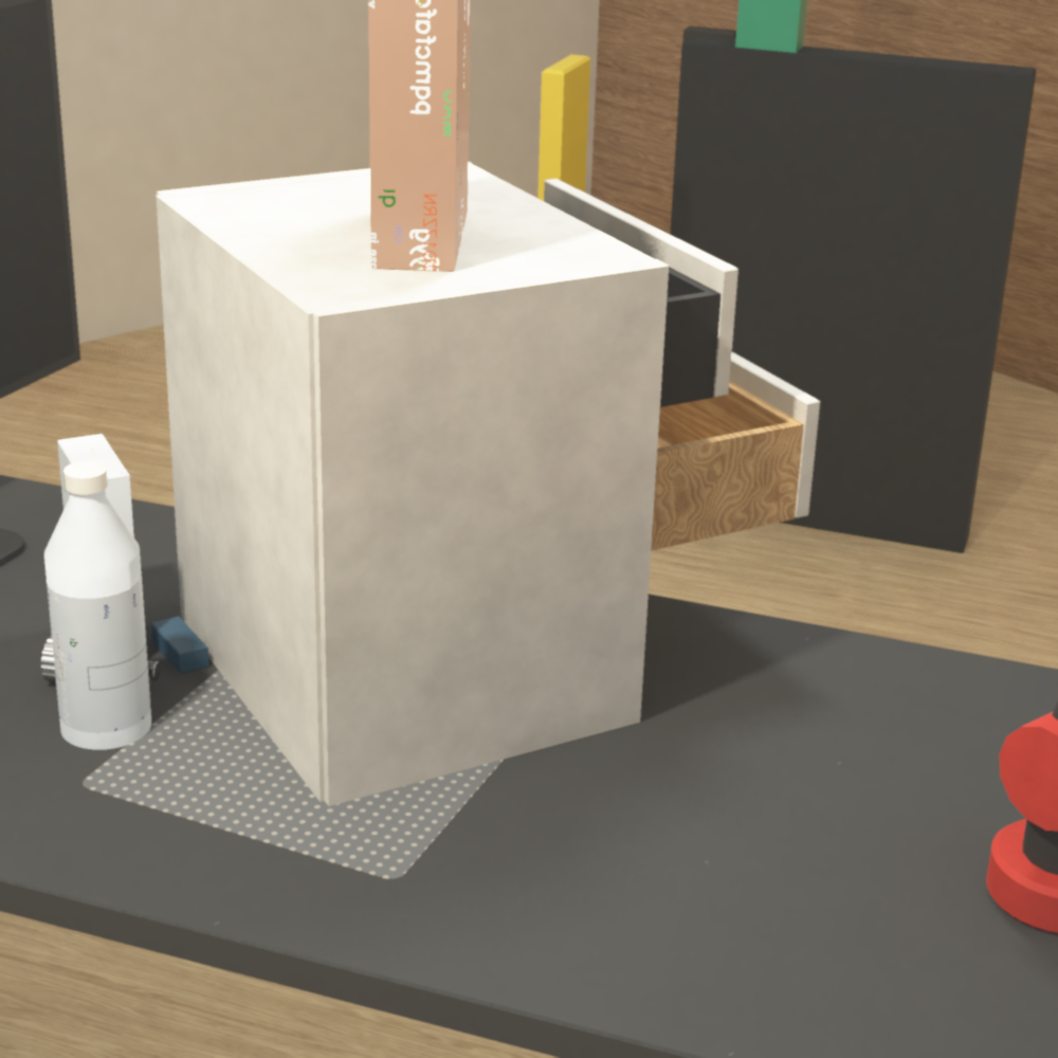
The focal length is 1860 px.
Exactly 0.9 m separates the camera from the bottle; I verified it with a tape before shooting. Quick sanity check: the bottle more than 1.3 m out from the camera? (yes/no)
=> No
